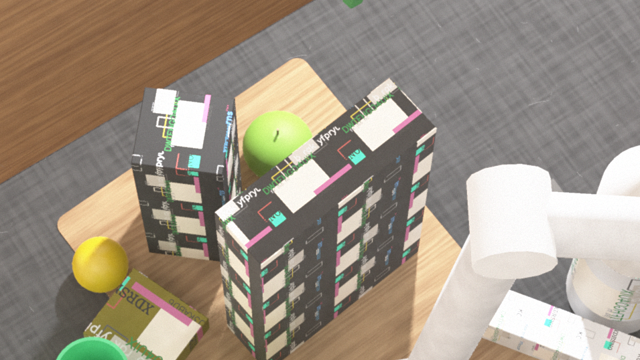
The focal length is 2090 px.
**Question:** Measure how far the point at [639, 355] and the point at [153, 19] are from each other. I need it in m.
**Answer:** 0.67

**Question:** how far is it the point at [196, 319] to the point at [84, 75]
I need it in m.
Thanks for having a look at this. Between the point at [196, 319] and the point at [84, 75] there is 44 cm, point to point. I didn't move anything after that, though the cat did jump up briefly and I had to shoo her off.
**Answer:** 0.44

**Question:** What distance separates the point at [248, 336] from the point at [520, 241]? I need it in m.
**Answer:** 0.57

